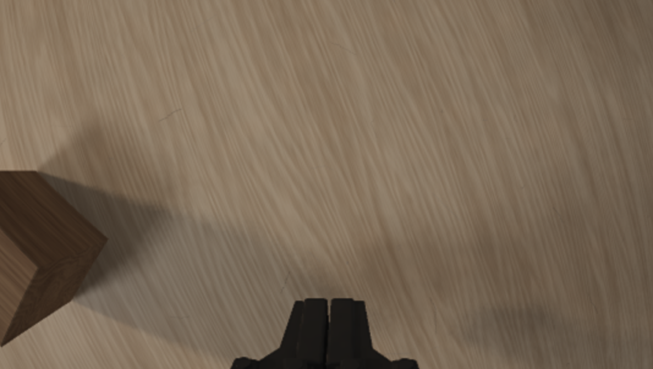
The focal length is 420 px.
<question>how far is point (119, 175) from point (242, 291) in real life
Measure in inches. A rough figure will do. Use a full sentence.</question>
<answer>A string stretched from point (242, 291) to point (119, 175) would measure 3 inches.</answer>
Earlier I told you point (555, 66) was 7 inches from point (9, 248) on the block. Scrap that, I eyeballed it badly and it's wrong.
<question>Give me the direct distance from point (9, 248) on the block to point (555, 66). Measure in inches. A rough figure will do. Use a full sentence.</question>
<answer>The vector from point (9, 248) on the block to point (555, 66) has a length of 10 inches.</answer>
